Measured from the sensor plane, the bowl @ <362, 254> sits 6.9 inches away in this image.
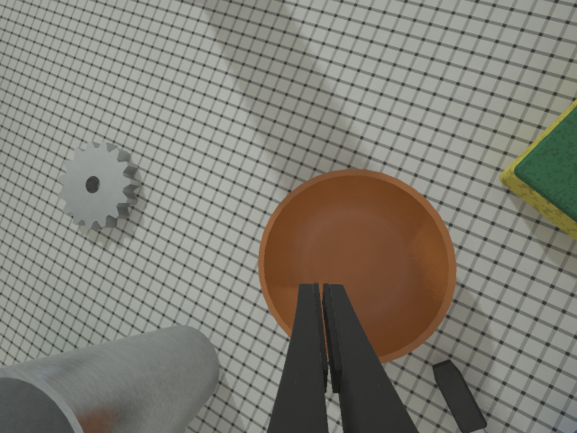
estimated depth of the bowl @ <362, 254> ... 6.9 inches
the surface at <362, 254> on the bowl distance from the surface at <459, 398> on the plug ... 3.1 inches
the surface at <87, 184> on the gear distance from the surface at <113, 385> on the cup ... 5.7 inches
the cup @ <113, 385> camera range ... 4.8 inches
